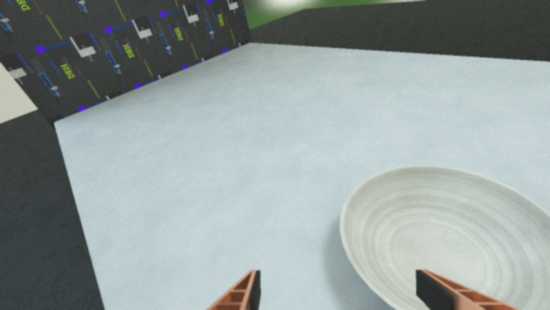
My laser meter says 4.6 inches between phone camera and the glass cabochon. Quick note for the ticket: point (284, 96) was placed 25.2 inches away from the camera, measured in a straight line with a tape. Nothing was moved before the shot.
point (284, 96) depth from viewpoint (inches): 25.2
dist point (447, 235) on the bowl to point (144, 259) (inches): 13.7
